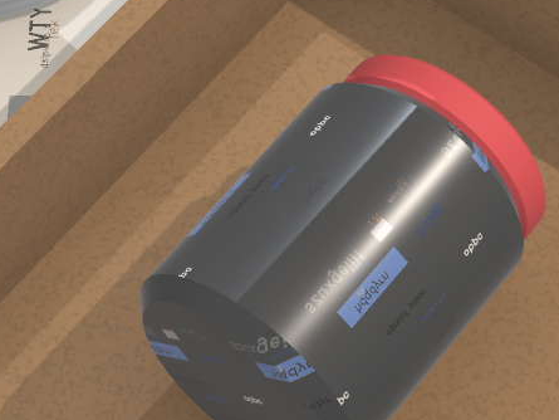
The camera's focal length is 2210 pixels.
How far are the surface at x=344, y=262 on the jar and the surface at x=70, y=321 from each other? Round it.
About 13 centimetres
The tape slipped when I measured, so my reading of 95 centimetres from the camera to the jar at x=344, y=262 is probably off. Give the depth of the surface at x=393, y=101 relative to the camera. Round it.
About 70 centimetres
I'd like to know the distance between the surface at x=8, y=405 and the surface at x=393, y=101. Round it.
About 17 centimetres
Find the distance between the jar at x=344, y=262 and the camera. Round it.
About 67 centimetres
